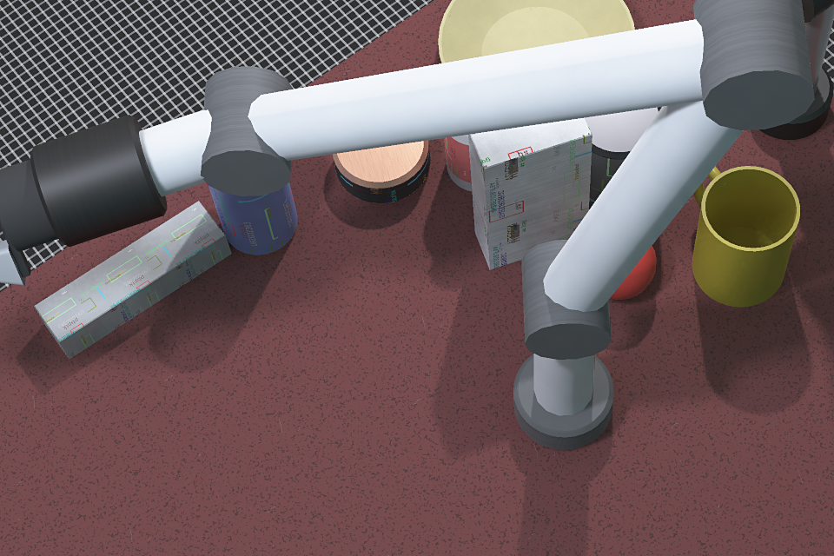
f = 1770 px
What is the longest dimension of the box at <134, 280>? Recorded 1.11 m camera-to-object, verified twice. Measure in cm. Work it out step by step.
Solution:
Distance: about 111.0 cm (from the question)
Edge pixels: (50, 333), (217, 225)
Span in pixels = sqrt((217 - 50)^2 + (333 - 225)^2) = 199 px
True span = distance * span in pixels / focal length = 111.0 * 199 / 1770 = 12.5 cm
